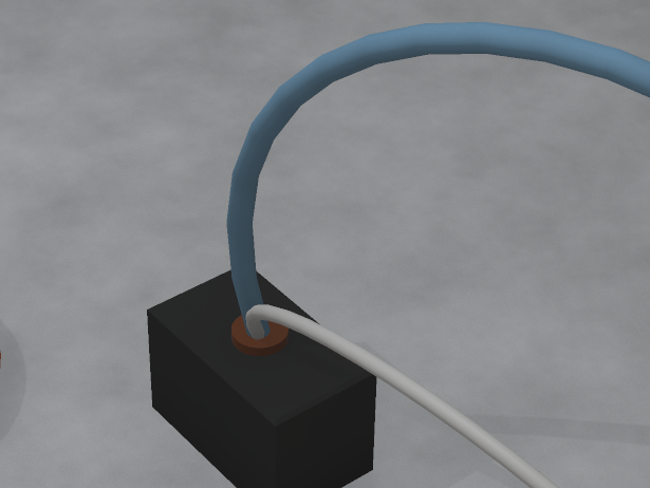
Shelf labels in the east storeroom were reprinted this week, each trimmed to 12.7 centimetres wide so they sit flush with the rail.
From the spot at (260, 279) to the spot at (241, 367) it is 6.4 centimetres.
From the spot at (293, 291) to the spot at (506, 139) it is 19.1 centimetres.
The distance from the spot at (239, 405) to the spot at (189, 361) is 3.9 centimetres.
